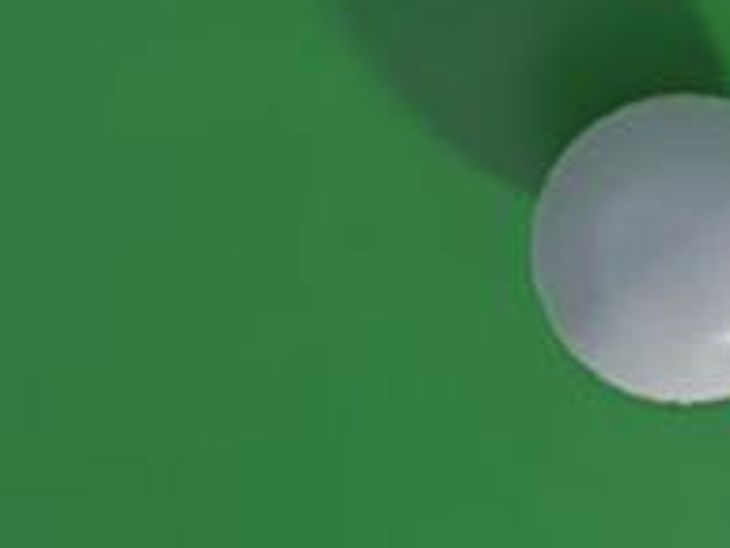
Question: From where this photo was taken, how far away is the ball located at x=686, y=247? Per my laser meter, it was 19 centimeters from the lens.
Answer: 19 centimeters

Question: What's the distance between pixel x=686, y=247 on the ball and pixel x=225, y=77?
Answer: 7.4 centimeters

